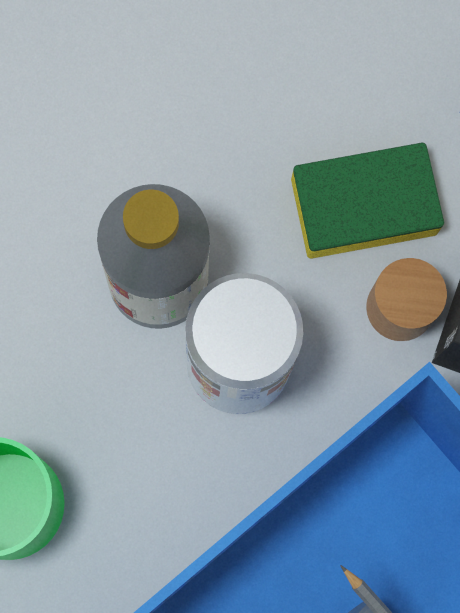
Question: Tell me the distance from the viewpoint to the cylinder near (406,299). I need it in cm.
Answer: Roughly 88.2 cm

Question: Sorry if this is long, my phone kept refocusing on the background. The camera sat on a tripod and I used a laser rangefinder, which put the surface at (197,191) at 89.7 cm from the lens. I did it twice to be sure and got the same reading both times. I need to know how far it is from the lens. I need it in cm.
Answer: 89.7 cm

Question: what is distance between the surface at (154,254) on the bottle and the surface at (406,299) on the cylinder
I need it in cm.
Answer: Roughly 16.9 cm

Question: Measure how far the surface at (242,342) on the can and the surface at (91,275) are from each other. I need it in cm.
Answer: Roughly 15.9 cm

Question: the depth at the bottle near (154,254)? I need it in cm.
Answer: Roughly 75.3 cm

